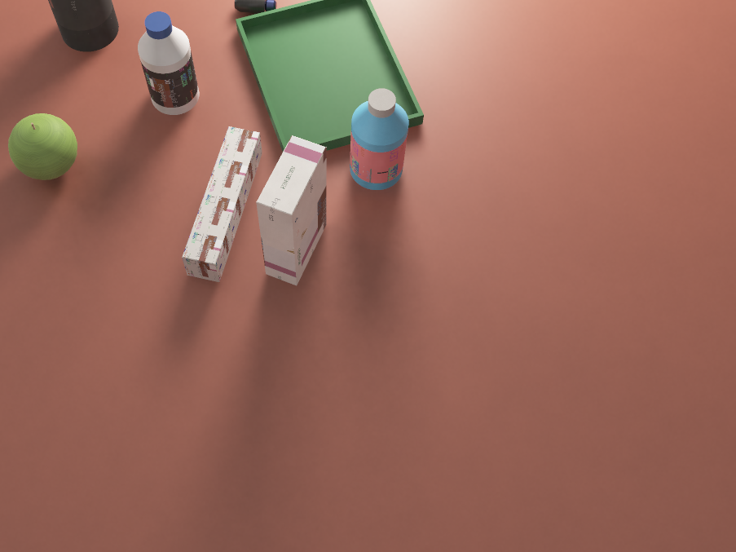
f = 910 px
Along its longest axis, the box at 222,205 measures 7 inches.
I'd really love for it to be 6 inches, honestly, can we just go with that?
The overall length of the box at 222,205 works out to 7 inches.
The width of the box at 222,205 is 2 inches.
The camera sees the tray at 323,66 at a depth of 46 inches.
